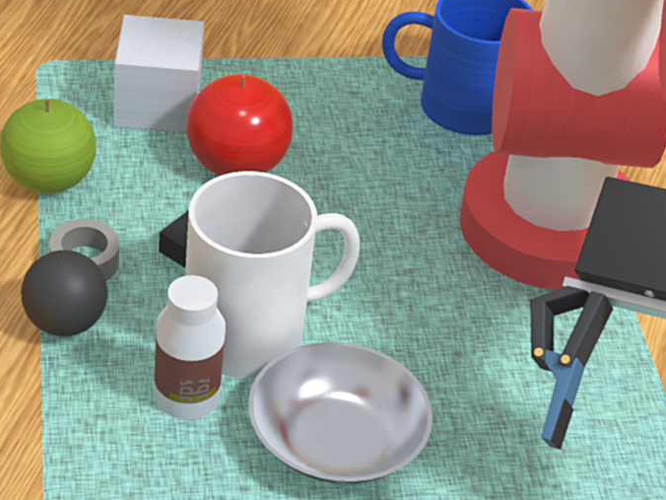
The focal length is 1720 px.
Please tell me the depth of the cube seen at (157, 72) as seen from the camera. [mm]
1255 millimeters.

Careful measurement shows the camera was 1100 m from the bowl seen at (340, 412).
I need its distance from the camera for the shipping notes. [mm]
I think there's been a mix-up: it looks like 1100 millimeters, not 1100 m.

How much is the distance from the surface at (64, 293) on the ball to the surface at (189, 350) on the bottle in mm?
101 millimeters.

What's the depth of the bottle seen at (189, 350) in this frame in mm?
1045 millimeters.

